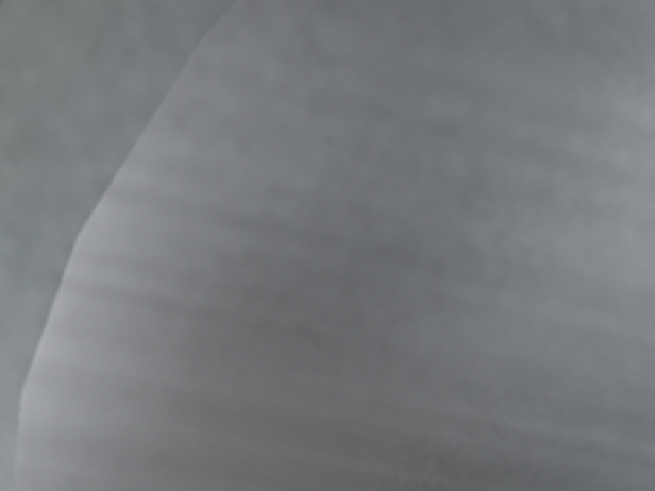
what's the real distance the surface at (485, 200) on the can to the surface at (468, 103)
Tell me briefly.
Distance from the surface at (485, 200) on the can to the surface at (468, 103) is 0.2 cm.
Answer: I get 0.2 cm.
